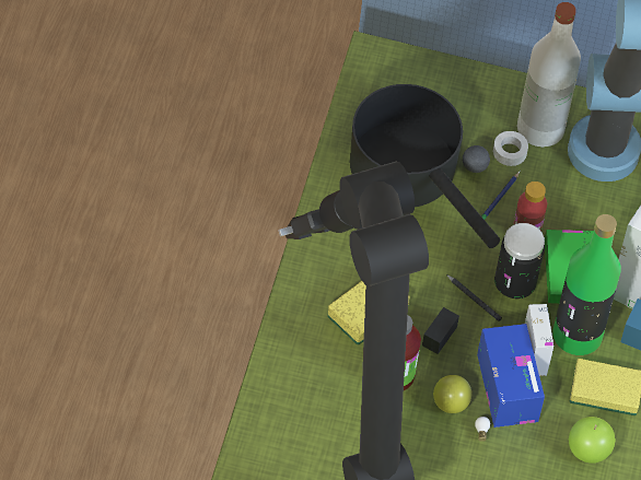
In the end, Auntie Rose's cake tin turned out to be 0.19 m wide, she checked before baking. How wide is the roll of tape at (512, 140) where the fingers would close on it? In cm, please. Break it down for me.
Depth ≈ 463.3 cm
Endpoints: (493, 148), (527, 148)
Span in pixels = 527 - 493 = 34 px
Focal length ≈ 2970 px
True span = depth × span in pixels / focal length = 463.3 × 34 / 2970 = 5.3 cm
